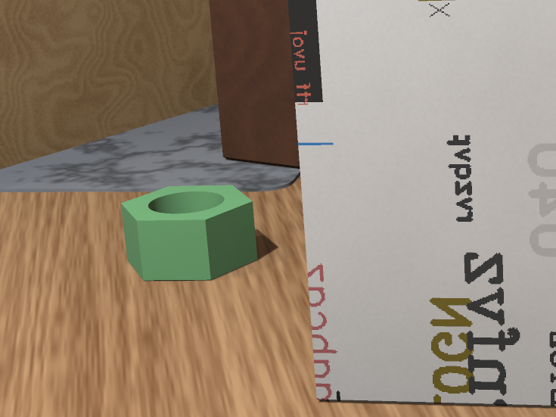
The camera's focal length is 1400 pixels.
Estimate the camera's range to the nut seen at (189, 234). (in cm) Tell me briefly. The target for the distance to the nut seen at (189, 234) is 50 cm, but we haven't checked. Somewhere near 37.1 cm.
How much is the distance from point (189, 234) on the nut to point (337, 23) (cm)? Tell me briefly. 11.5 cm
